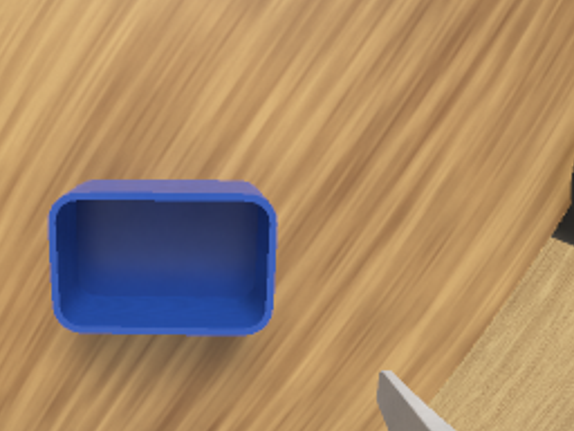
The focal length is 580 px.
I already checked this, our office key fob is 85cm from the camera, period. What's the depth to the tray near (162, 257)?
It's roughly 26.4cm from the lens.
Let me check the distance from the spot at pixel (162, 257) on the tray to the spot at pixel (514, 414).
Around 106.4cm, point to point.
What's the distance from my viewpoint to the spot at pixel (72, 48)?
Maybe 24.3cm.
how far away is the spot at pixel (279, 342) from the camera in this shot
The spot at pixel (279, 342) sits about 28.4cm away.
